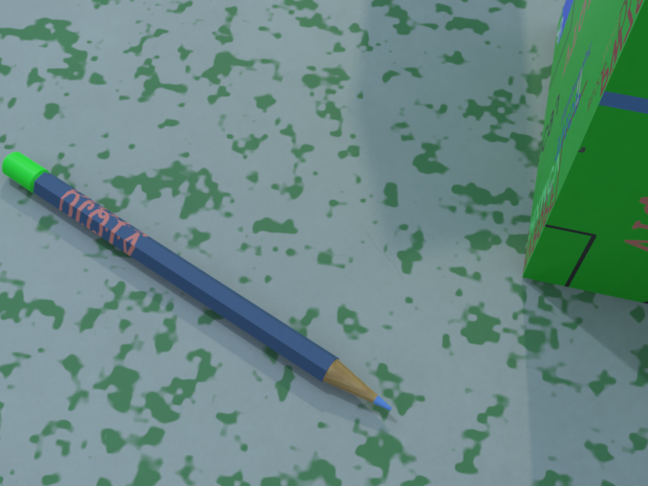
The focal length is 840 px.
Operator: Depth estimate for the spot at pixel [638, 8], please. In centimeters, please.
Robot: 15 centimeters, roughly.
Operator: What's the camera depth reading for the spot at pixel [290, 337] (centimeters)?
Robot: Somewhere near 21.8 centimeters.
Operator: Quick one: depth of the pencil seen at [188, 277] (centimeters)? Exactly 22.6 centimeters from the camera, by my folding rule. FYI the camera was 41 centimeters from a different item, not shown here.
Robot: Based on your figure, 22.6 centimeters.
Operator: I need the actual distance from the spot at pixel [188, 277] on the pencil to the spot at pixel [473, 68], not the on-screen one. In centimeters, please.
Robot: It comes to 11.8 centimeters.
